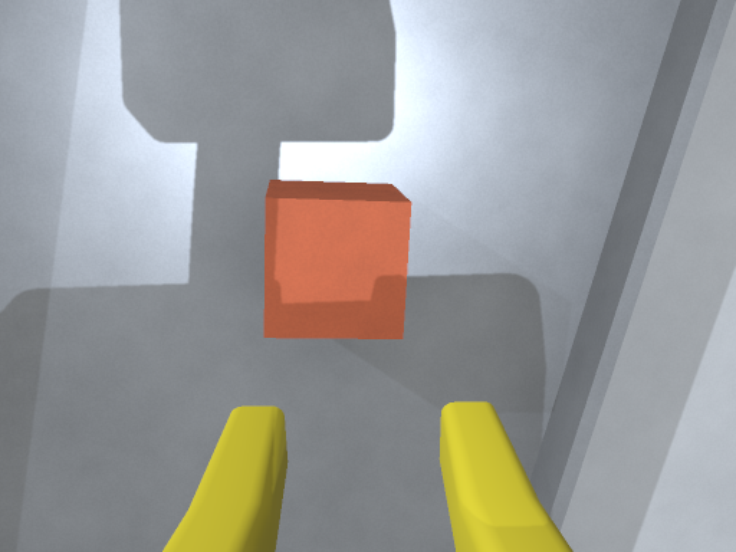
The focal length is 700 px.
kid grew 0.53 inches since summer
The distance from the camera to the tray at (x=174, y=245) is 9.3 inches.
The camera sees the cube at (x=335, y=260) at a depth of 7.9 inches.
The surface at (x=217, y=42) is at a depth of 8.7 inches.
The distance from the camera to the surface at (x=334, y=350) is 9.9 inches.
